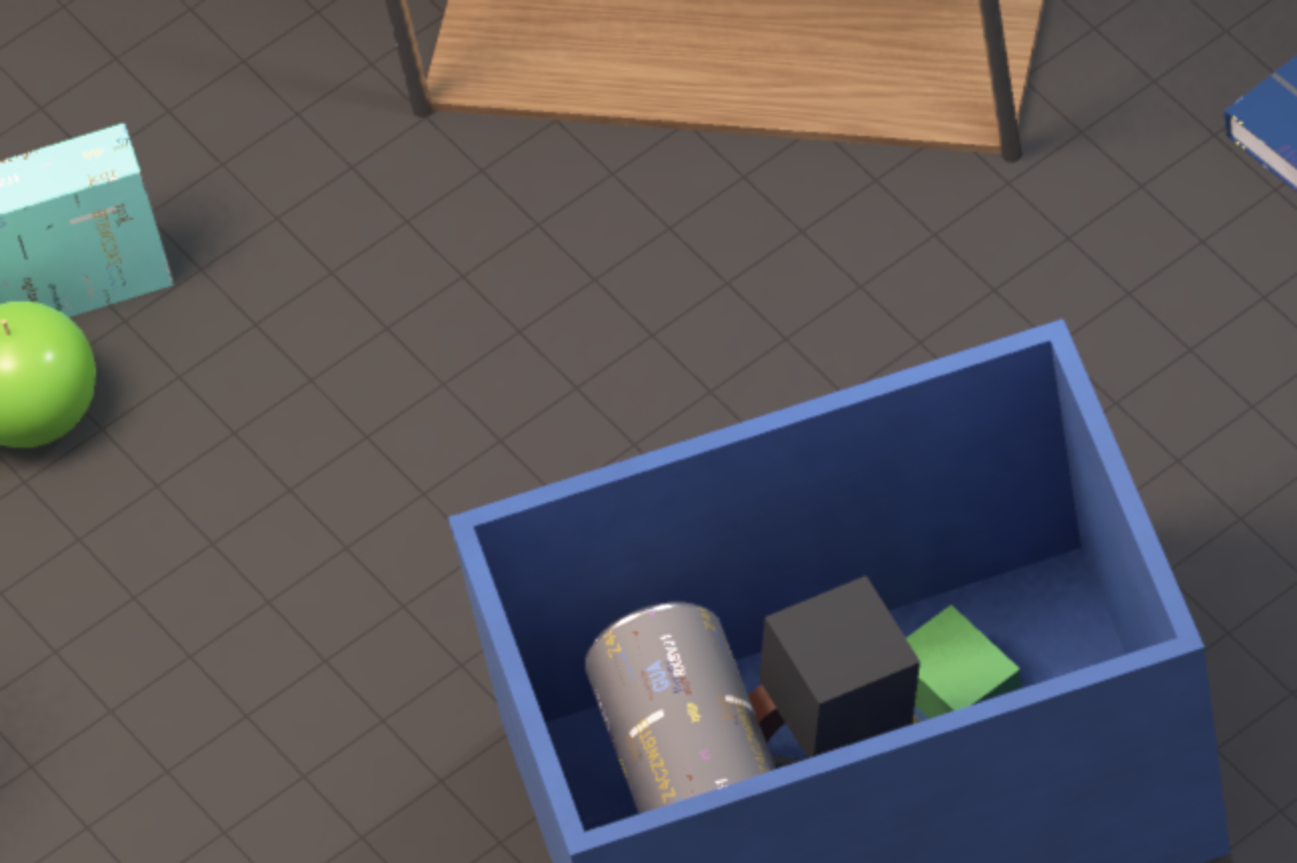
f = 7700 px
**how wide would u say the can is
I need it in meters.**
The span of the can from edge to edge is 0.06 m.

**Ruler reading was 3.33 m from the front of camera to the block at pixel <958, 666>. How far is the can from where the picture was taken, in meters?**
The distance between the lens and the can is 3.23 m.

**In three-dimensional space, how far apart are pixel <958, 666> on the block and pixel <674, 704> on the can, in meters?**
Straight-line distance, pixel <958, 666> on the block to pixel <674, 704> on the can: 0.15 m.

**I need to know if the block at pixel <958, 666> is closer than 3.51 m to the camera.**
yes

